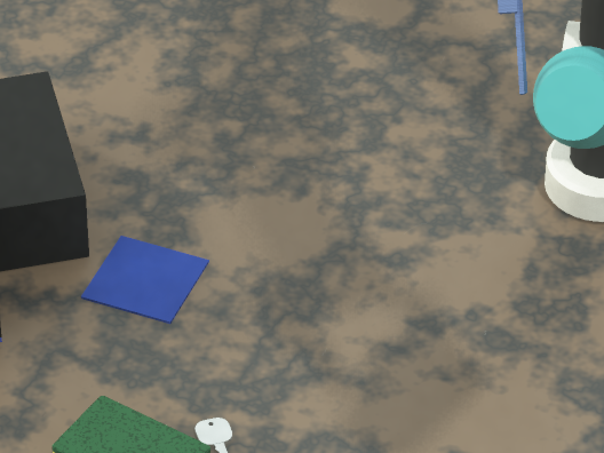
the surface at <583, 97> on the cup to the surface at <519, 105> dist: 0.6 metres
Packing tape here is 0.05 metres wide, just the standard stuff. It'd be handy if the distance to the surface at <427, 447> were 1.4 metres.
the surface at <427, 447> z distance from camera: 2.6 metres
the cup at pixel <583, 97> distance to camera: 2.3 metres
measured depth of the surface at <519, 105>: 2.9 metres
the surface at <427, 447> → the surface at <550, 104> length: 0.4 metres
